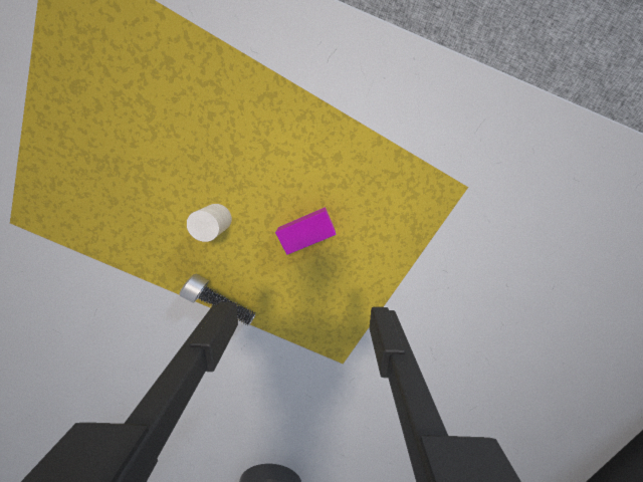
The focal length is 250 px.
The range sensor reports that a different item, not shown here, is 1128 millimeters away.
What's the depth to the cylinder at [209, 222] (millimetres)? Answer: 203 millimeters
